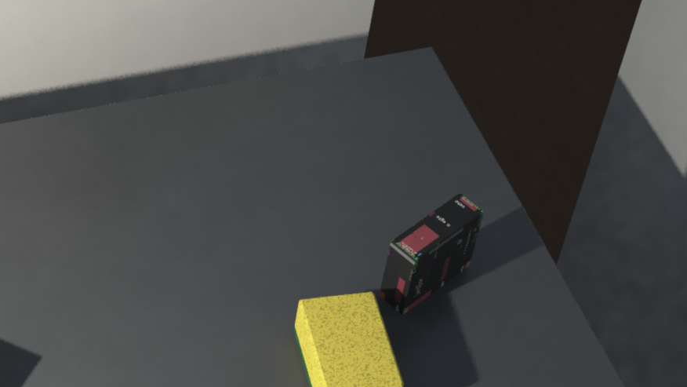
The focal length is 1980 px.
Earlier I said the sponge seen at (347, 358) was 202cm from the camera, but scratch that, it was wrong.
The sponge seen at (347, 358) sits 153cm from the camera.
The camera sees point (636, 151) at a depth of 198cm.
